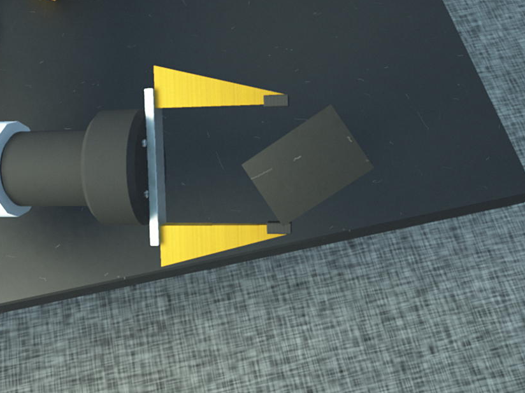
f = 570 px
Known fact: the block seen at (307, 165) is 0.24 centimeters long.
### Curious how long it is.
It looks closer to 6.7 centimeters, so I'd double-check that 0.24 centimeters.

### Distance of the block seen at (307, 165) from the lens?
36 centimeters

